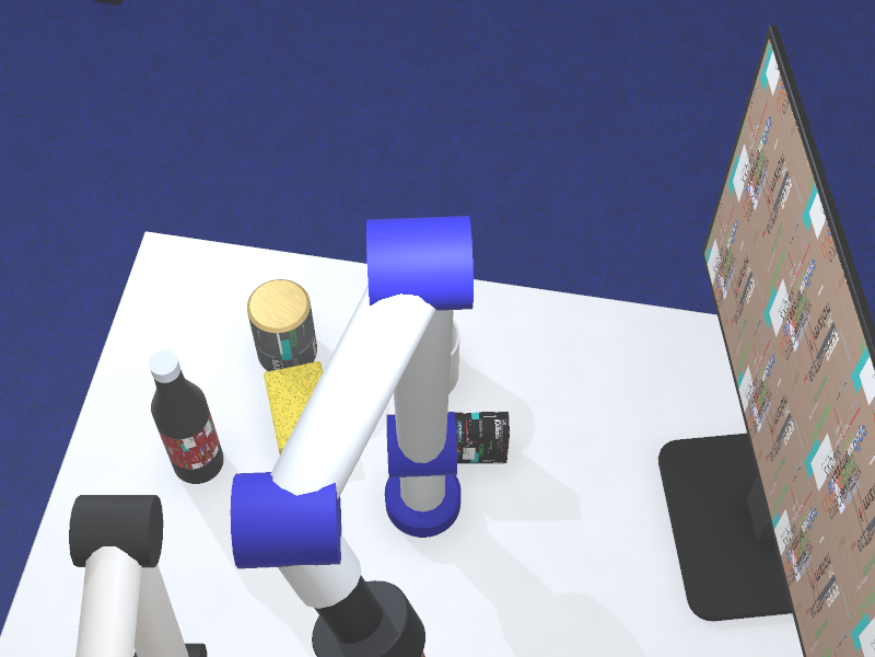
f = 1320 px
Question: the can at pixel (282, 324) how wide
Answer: 0.07 metres

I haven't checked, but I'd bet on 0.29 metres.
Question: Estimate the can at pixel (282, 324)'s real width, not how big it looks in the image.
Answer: 0.07 metres

